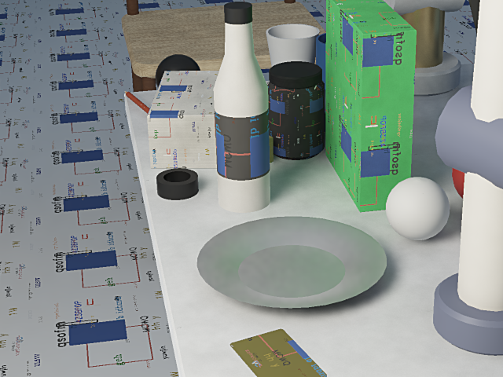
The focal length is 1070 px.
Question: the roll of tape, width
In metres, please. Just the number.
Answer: 0.05

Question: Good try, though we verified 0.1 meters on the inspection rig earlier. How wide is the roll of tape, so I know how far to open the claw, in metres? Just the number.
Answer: 0.1

